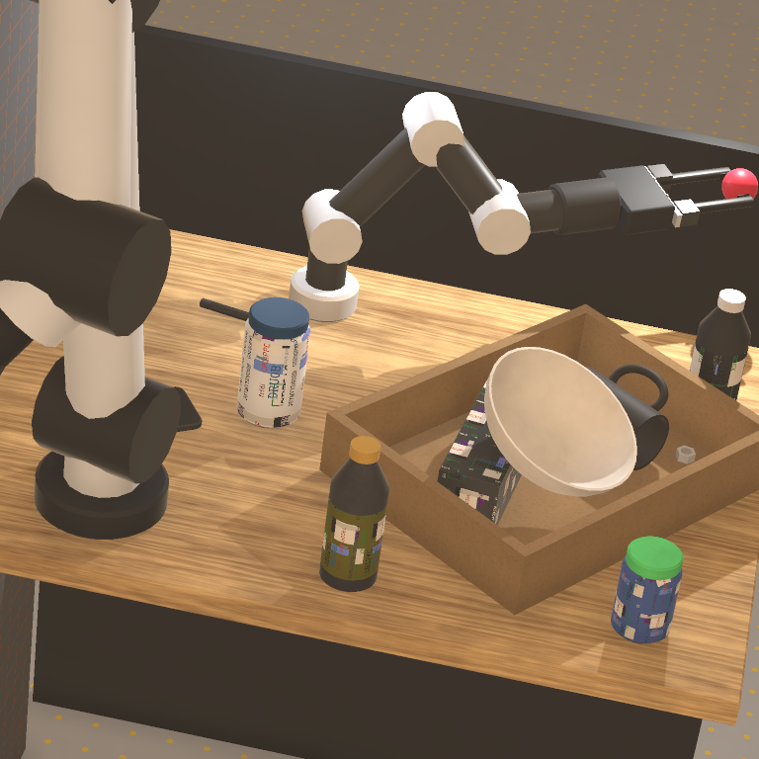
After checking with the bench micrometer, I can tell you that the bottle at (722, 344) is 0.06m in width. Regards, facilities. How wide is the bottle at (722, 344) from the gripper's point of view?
0.06m
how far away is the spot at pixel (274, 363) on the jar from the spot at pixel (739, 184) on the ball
0.64m
